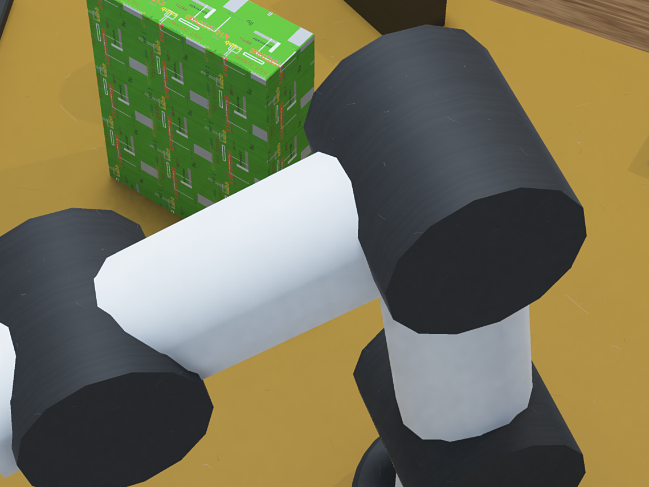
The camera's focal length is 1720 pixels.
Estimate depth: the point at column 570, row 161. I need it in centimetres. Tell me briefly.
Close to 137.2 cm.
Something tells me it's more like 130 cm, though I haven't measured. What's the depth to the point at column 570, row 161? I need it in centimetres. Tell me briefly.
137.2 cm.
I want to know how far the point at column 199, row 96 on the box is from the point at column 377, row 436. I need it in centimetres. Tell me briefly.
Roughly 26.9 cm.
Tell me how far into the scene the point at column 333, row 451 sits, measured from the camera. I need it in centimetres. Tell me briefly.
120 cm from the camera.
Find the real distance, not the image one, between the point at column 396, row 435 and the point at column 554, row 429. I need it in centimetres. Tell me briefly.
My estimate is 9.6 cm.
